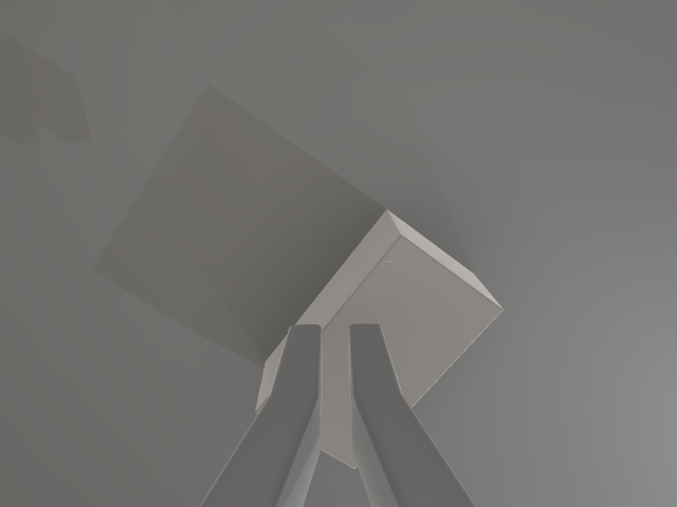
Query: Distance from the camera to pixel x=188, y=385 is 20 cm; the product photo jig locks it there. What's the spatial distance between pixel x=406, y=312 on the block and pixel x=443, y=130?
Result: Straight line: 6.7 cm.
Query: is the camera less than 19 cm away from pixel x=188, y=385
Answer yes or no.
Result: No.
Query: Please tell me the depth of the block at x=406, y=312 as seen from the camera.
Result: 15.5 cm.
